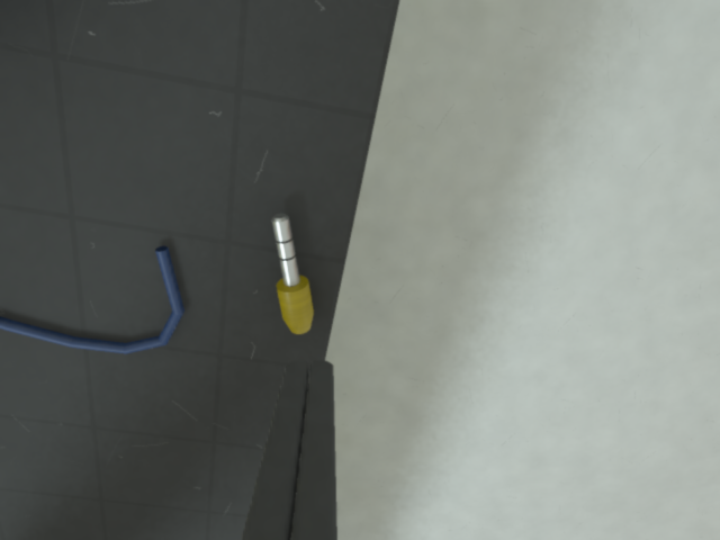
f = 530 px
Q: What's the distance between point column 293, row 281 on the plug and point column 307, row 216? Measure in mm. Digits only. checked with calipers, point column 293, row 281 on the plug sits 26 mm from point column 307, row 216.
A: 26
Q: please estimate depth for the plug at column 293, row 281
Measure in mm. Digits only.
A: 207
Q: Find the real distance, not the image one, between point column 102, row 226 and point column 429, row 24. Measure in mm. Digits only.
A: 665
